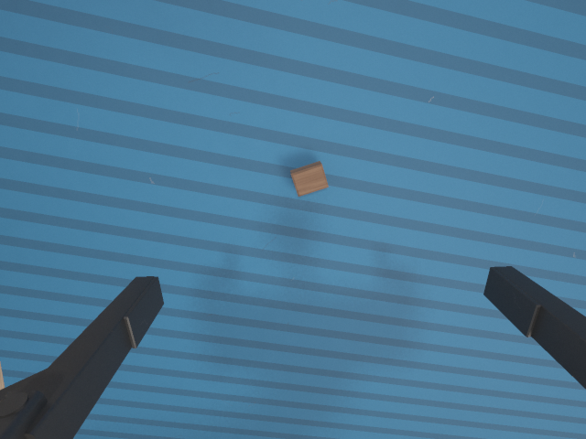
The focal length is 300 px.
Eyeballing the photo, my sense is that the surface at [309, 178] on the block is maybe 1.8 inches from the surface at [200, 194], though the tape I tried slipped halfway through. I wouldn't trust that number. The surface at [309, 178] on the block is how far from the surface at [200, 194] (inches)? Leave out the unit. 3.7
